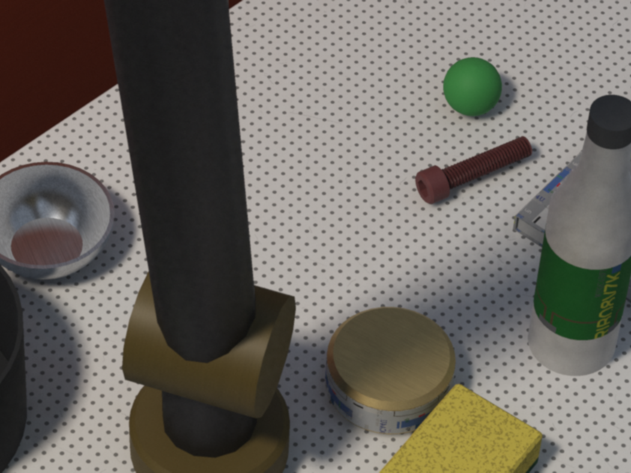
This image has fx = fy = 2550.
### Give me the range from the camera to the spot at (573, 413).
5.6 ft

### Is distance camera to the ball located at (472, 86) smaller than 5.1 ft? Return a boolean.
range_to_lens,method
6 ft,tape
false

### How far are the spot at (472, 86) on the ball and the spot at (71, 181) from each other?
1 ft

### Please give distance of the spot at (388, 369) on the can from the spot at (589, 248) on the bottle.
0.5 ft

